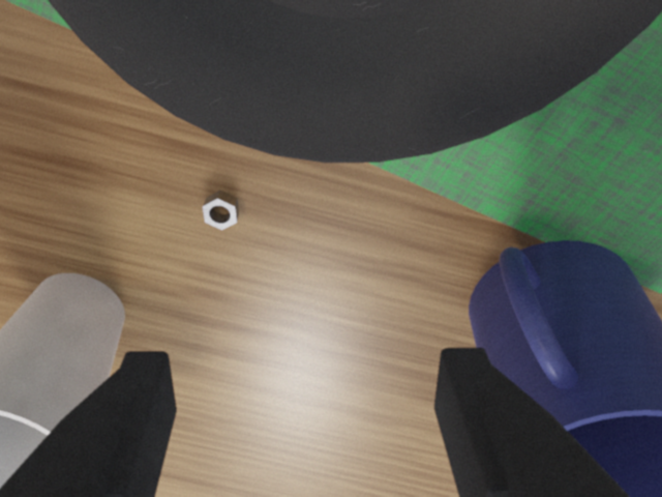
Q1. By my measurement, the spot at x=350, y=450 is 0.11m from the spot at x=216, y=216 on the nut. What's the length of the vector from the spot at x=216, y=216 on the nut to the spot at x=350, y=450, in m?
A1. 0.11m

